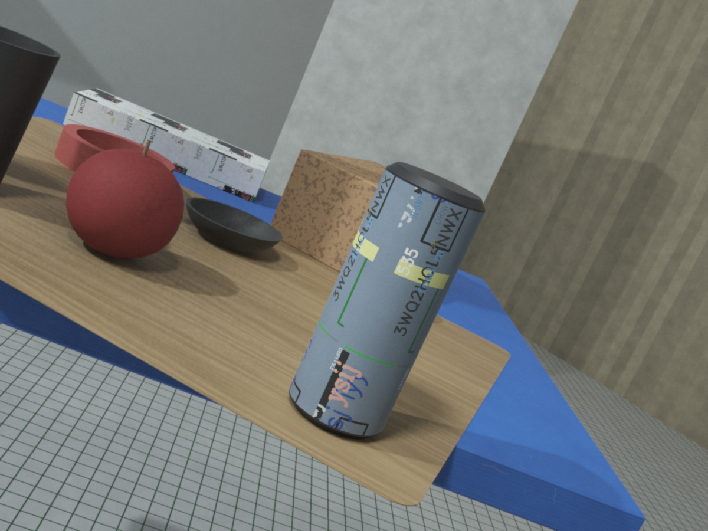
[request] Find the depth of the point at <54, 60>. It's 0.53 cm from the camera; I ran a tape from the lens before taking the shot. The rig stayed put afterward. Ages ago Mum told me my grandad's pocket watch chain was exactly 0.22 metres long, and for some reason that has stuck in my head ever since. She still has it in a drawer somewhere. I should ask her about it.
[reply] It looks closer to 0.529 metres, so I'd double-check that 0.53 cm.
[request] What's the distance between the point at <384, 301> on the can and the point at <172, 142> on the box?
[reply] 0.503 metres
